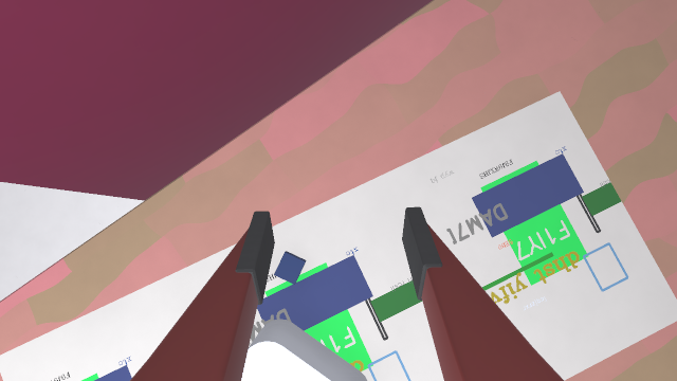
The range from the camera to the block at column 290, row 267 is 0.312 m.
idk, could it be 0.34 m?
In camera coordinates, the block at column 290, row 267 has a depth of 0.312 m.
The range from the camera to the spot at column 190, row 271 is 0.322 m.
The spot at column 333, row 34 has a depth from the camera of 0.837 m.
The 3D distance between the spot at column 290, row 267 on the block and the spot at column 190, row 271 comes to 0.099 m.
